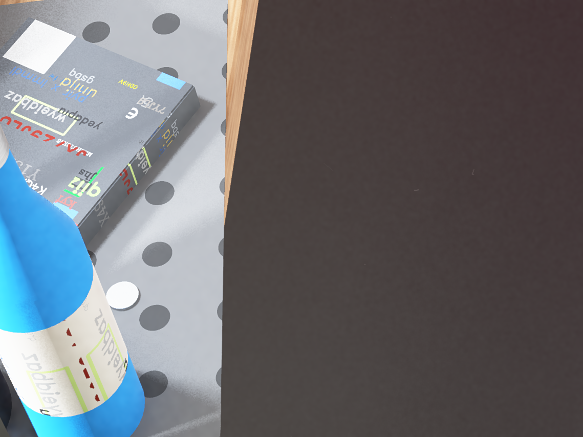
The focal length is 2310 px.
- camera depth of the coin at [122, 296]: 124.5 centimeters.
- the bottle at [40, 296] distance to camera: 107.9 centimeters.
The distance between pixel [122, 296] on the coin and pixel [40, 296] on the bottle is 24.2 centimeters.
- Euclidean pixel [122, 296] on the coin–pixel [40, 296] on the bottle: 24.2 centimeters.
